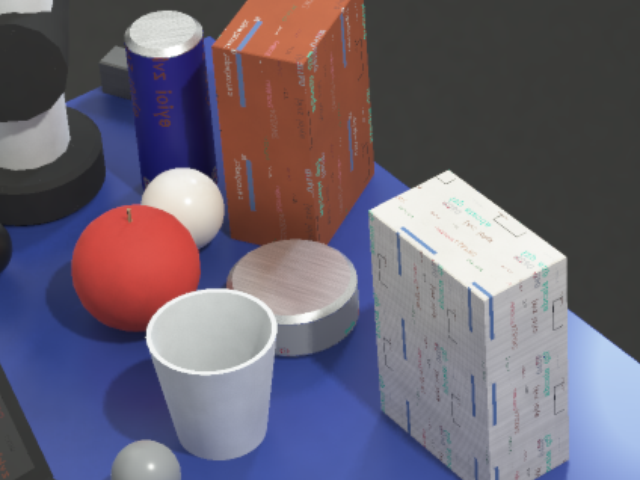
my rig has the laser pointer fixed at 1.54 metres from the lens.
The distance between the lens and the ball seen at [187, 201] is 1.91 metres.
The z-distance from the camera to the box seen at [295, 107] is 1.85 metres.
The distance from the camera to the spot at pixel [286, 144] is 1.88 metres.
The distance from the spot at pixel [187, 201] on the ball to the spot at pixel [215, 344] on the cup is 0.14 metres.
